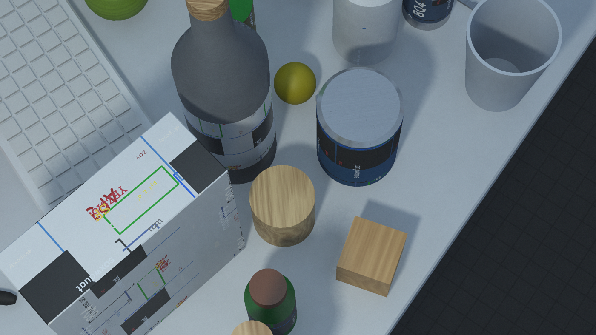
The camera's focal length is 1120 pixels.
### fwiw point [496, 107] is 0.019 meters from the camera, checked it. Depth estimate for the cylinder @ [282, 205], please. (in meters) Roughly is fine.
0.96 meters.

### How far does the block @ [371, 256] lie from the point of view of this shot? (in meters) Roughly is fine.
It's roughly 0.96 meters from the lens.

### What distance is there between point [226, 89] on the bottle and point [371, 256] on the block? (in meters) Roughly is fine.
Approximately 0.21 meters.

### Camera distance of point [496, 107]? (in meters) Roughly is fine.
About 1.04 meters, going by the photo. Is 0.019 meters a typo?

